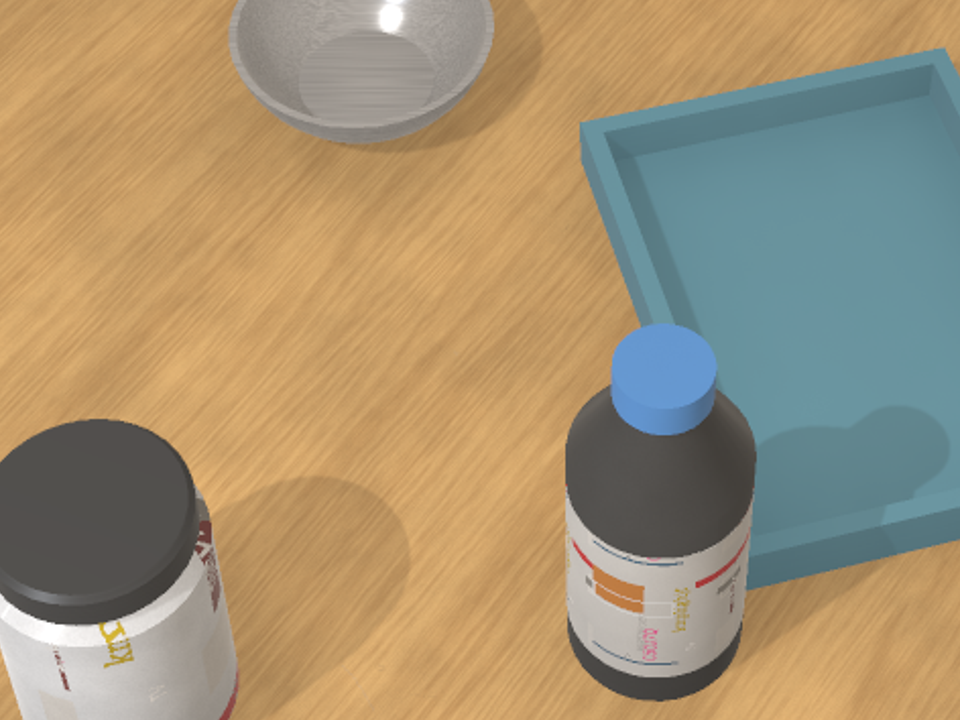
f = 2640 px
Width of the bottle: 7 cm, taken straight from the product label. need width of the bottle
7 cm
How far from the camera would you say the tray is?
Approximately 120 cm
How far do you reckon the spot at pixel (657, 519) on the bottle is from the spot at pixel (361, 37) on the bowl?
Approximately 41 cm
